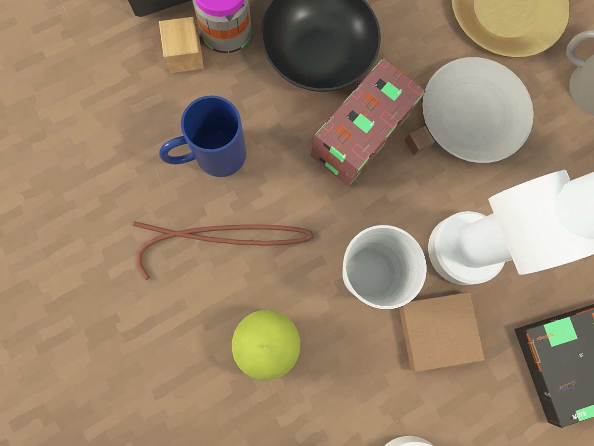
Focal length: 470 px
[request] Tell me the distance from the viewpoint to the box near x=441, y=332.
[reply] Approximately 57.5 cm
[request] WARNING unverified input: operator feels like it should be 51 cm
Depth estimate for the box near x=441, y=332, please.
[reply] Approximately 57.5 cm
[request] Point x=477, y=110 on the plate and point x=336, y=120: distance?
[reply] Approximately 22.2 cm
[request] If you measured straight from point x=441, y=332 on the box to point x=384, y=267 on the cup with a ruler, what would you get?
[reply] Approximately 10.3 cm
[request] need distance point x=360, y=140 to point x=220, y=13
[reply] Approximately 22.6 cm
